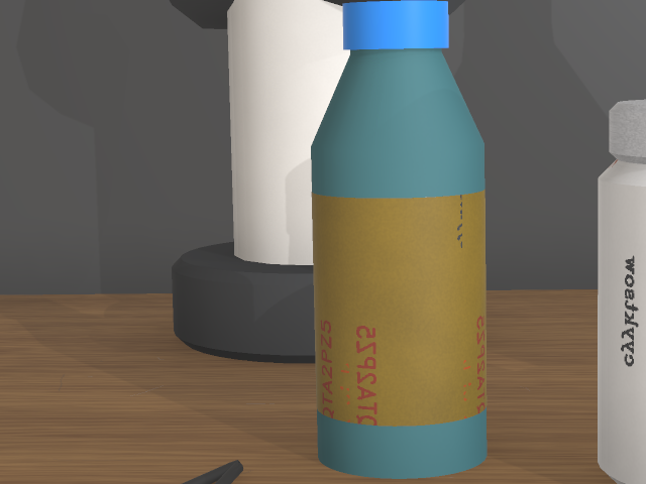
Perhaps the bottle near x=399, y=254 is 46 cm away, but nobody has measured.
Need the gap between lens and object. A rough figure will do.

40 cm

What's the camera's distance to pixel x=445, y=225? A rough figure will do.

40 cm

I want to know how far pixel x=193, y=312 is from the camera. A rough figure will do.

58 cm

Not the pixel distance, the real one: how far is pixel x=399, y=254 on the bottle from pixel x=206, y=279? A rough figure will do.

19 cm

